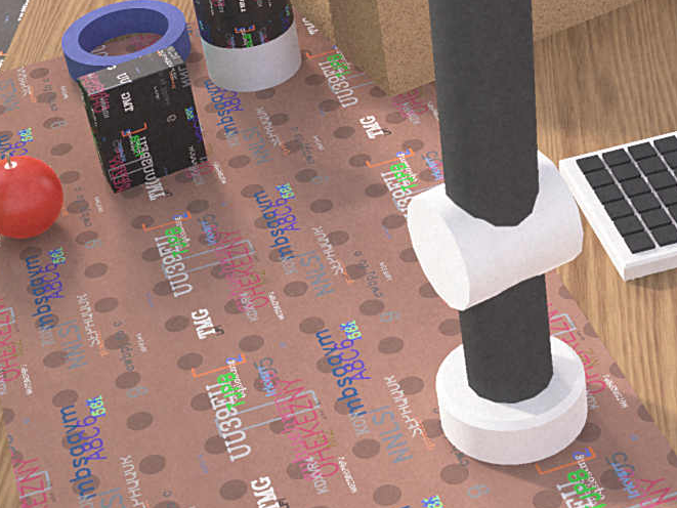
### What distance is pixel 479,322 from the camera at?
approx. 94.5 cm

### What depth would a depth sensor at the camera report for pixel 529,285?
approx. 93 cm

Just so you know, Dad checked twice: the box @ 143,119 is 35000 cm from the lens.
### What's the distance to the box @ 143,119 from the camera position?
Roughly 123.7 cm. The 35000 cm figure must have the wrong number or unit.

